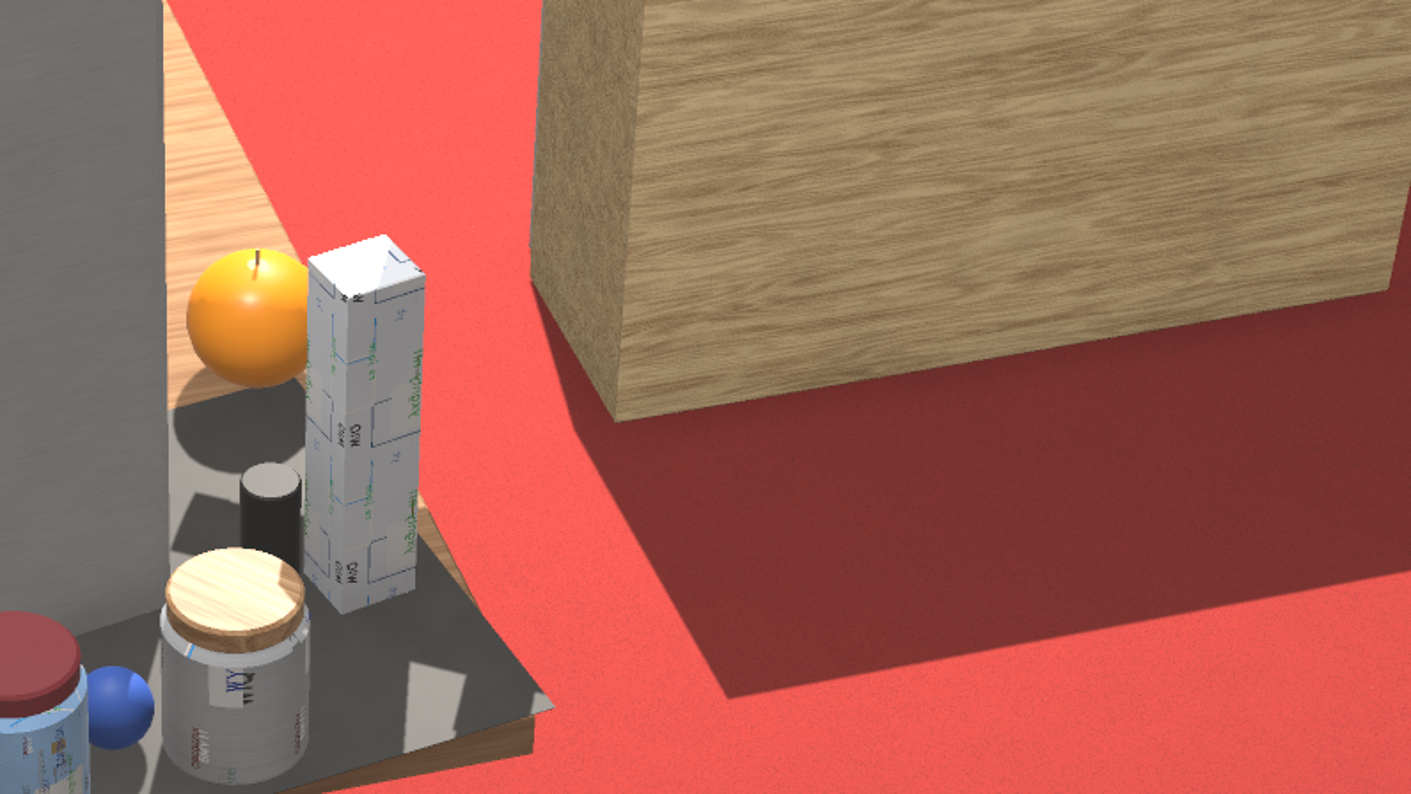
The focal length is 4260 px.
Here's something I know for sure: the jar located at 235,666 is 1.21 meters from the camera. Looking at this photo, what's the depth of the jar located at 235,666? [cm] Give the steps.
Distance from the camera = 121.0 cm (as stated)
So the depth is 121.0 cm.
